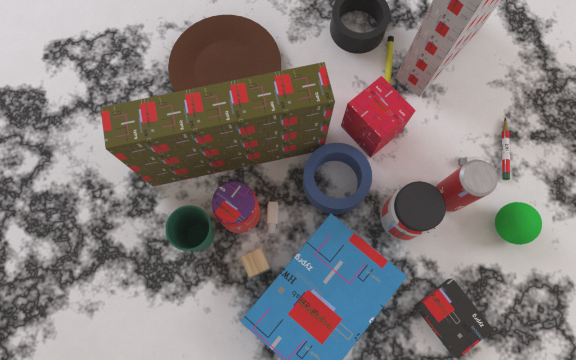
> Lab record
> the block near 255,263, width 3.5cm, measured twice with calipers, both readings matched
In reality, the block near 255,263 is 3.5cm wide.
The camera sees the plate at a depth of 82.8cm.
